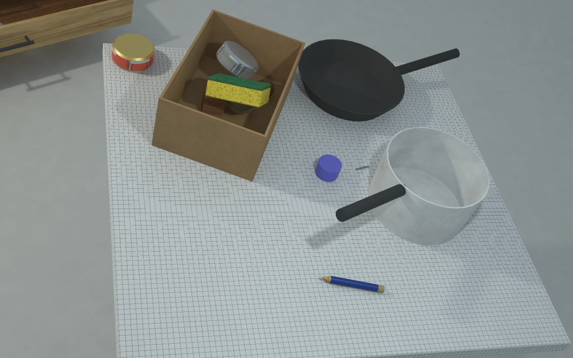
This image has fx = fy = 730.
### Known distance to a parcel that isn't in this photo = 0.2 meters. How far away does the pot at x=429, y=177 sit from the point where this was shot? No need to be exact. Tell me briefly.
1.5 meters from the camera.

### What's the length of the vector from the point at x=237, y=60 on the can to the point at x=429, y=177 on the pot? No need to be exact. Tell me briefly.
About 0.5 meters apart.

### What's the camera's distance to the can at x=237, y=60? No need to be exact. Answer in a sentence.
It's roughly 1.4 meters from the lens.

